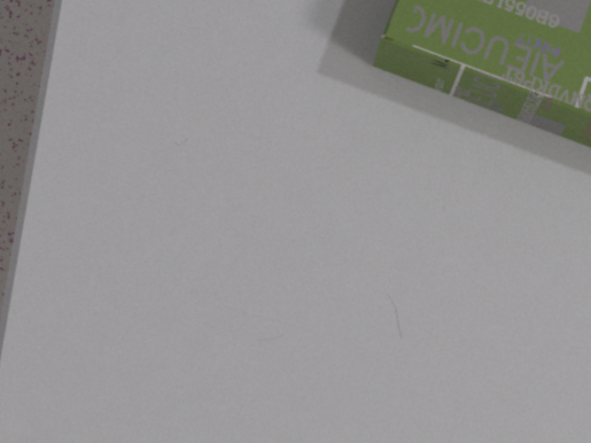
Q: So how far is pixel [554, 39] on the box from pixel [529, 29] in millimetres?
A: 7 mm
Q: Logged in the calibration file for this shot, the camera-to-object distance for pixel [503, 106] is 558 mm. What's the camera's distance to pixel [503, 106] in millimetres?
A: 558 mm
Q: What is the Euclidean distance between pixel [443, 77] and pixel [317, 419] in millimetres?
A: 85 mm
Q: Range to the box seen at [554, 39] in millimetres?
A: 547 mm
